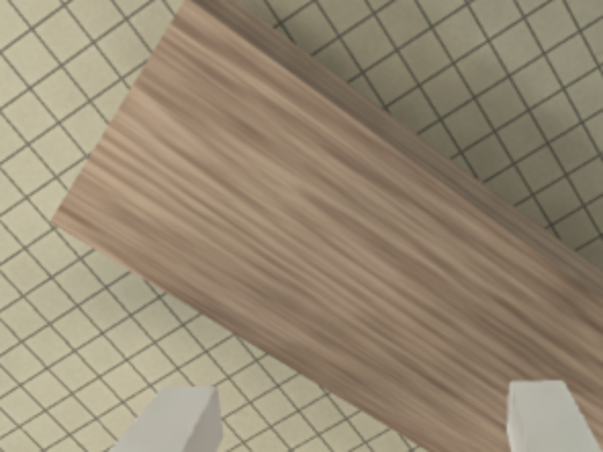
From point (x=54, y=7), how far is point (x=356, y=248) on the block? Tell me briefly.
Approximately 7.6 cm.
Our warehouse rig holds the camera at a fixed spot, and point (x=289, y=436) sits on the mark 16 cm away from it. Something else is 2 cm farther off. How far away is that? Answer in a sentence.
That would be 18 cm.
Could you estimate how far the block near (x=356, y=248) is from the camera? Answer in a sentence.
That's 11.1 cm.
